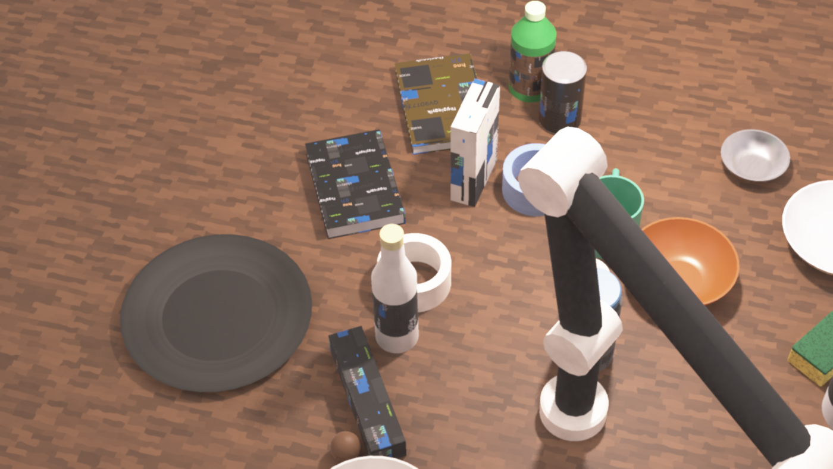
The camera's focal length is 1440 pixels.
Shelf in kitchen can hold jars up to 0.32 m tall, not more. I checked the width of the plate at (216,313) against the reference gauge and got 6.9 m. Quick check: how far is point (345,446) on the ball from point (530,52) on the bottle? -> 0.69 m
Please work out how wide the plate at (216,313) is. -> It looks closer to 0.27 m, so I'd double-check that 6.9 m.
